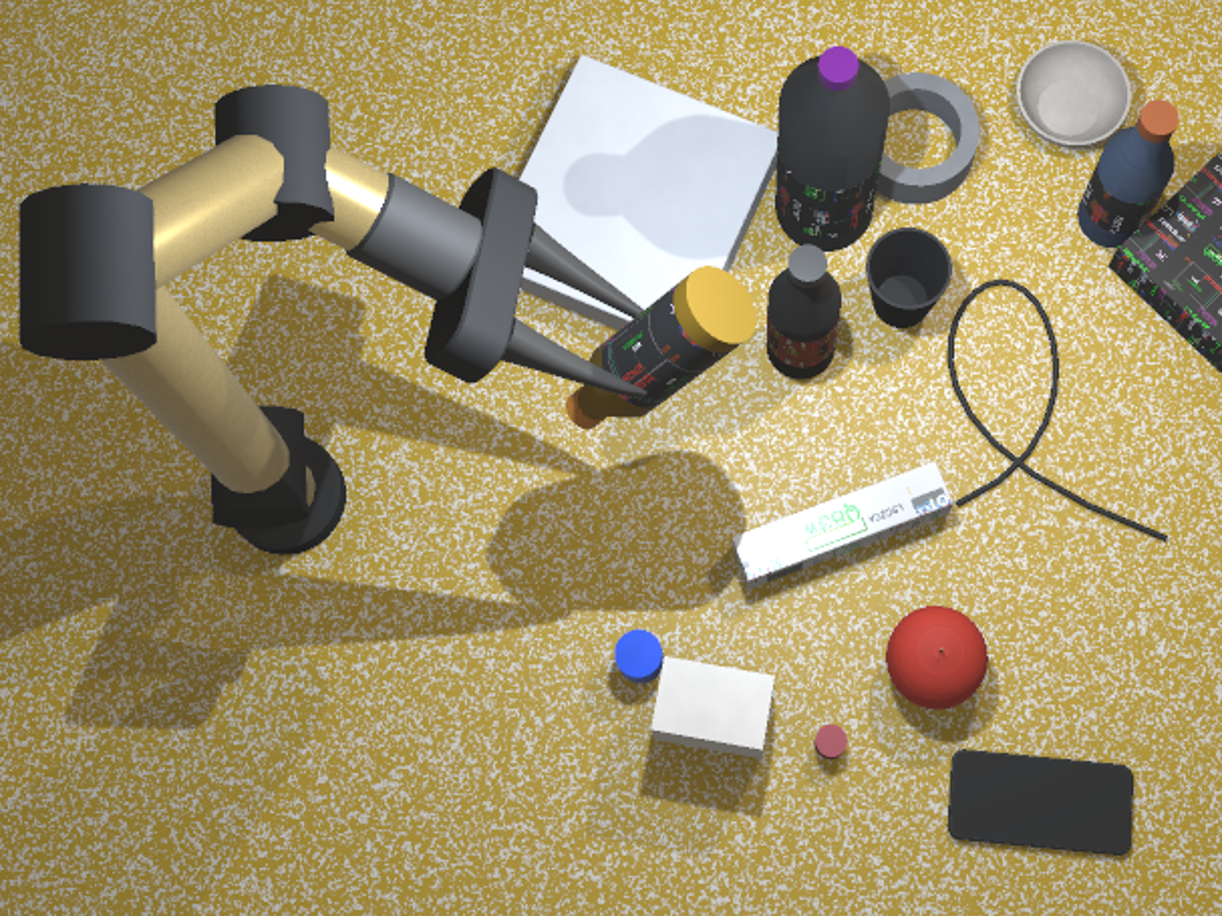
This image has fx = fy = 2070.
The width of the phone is 0.07 meters.
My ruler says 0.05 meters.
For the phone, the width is 0.05 meters.
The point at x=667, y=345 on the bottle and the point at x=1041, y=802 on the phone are 0.39 meters apart.
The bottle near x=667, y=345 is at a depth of 1.03 meters.
